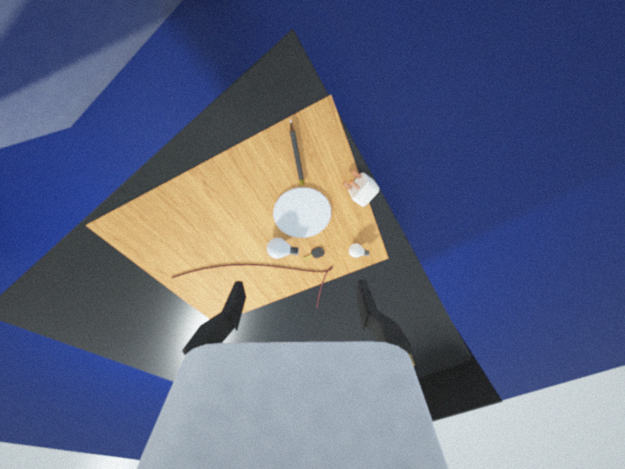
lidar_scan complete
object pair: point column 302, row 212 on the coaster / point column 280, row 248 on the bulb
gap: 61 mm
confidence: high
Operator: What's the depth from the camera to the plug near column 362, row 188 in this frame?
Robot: Depth: 287 mm.
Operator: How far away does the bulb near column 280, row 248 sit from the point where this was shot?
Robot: Depth: 338 mm.
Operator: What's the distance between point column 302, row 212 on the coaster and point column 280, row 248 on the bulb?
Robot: 61 mm, going by the figure you gave.
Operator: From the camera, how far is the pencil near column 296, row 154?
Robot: The camera is 281 mm from the pencil near column 296, row 154.
